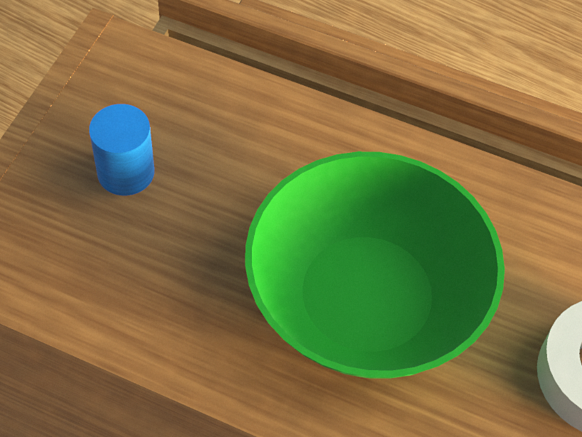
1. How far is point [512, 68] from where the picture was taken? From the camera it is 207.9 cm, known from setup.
207.9 cm.
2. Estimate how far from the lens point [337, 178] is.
Approximately 45.8 cm.
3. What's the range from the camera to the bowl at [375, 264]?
Approximately 46.1 cm.
